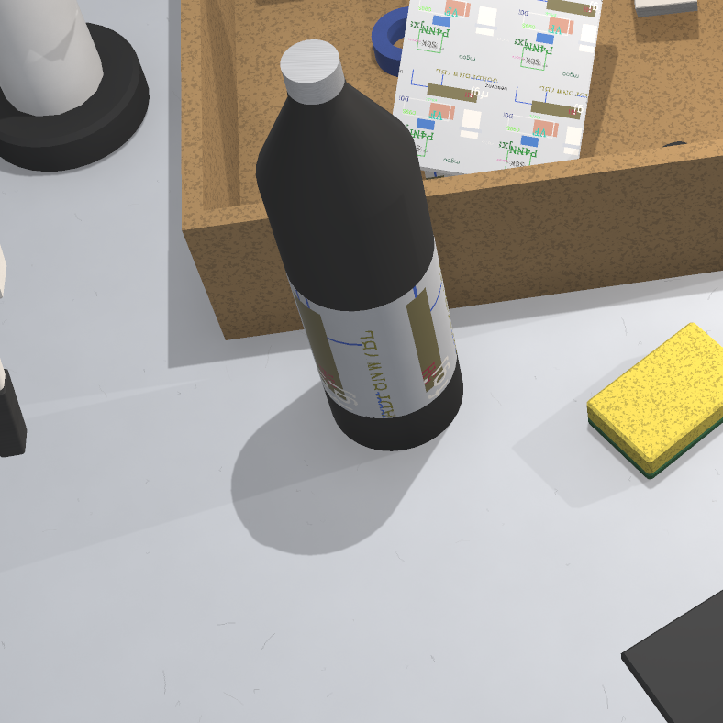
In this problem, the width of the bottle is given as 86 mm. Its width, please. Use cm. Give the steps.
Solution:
True span ≈ 8.6 cm (from the question)
Answer: 8.6 cm
